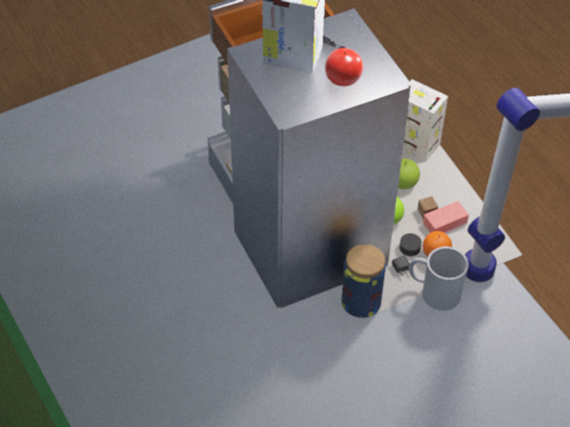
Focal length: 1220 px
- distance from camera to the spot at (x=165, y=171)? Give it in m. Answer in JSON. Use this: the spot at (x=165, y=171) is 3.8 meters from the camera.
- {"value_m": 3.8}
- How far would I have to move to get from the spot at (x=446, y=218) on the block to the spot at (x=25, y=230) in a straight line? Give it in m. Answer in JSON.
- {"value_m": 1.26}
